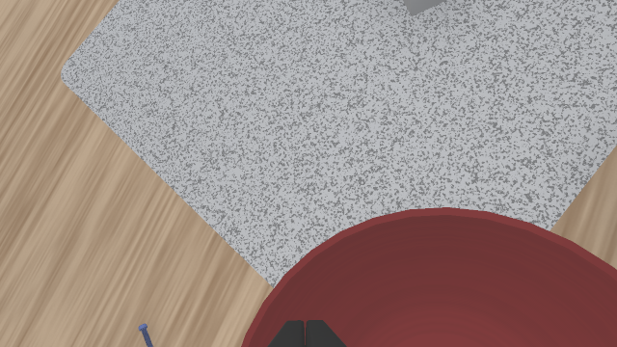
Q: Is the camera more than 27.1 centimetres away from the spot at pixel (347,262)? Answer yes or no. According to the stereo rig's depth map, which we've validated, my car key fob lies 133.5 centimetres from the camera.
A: no
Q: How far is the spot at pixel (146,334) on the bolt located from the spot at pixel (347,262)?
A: about 12.9 centimetres
